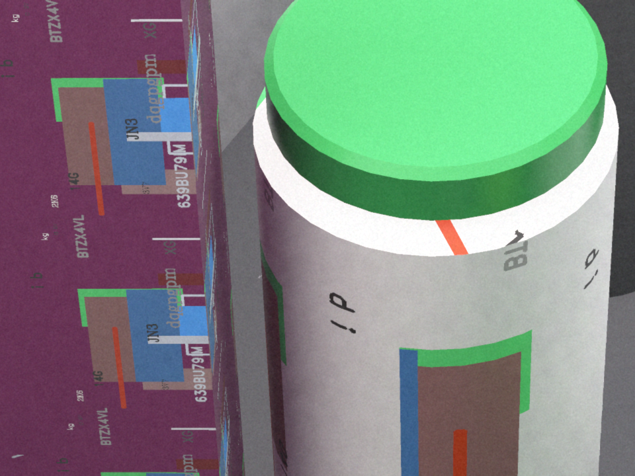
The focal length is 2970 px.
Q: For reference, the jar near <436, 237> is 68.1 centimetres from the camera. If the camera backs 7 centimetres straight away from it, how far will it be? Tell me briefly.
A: Going by the figure you gave, it's 75.1 centimetres.
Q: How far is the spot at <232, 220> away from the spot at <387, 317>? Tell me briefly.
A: I get 20.9 centimetres.
